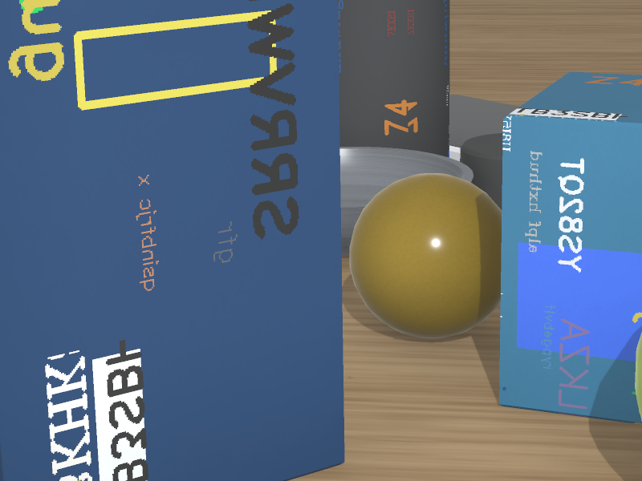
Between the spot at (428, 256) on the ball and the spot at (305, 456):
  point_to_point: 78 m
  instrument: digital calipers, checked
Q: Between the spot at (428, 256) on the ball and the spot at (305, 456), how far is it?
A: About 78 mm, going by the photo. Is 78 m a typo?
